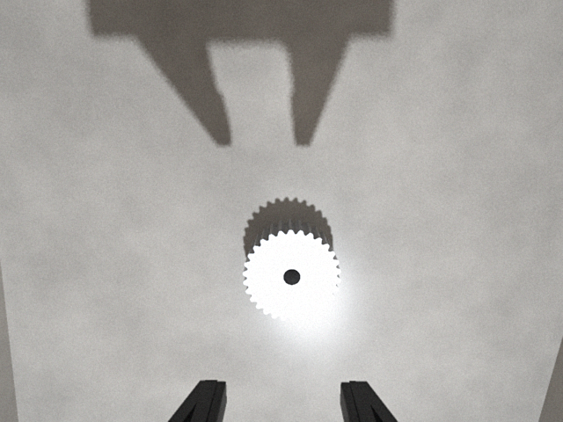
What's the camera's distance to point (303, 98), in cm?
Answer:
The camera is 16.3 centimetres from point (303, 98).
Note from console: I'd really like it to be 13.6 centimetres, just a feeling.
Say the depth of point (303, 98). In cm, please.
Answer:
It's 16.3 centimetres away.
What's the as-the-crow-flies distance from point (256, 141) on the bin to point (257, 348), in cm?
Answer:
Approximately 11.3 centimetres.
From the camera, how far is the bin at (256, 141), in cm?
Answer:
Approximately 16.8 centimetres.
